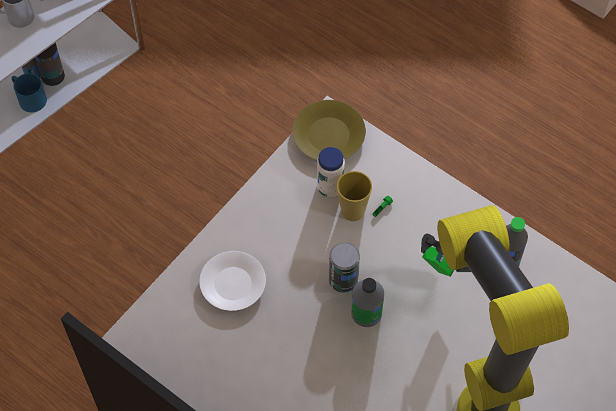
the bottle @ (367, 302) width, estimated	0.06 meters
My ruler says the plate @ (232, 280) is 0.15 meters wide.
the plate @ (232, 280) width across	0.15 meters
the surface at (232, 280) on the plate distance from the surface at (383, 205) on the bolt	0.4 meters
